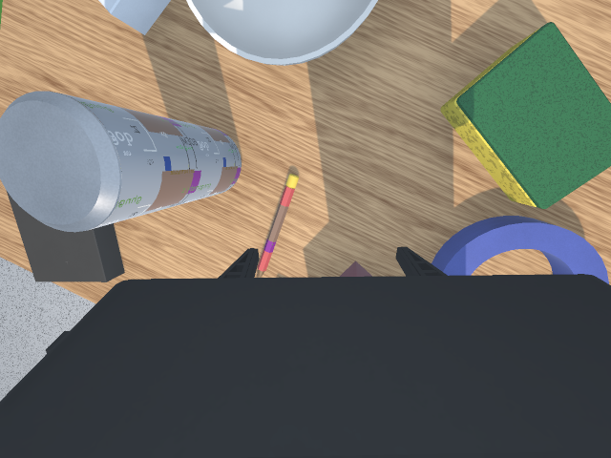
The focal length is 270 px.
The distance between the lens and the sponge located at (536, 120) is 16 centimetres.
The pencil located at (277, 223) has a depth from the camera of 22.7 centimetres.
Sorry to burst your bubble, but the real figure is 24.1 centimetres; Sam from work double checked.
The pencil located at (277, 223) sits 24.1 centimetres from the camera.
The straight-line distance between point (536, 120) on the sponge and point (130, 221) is 33.8 centimetres.
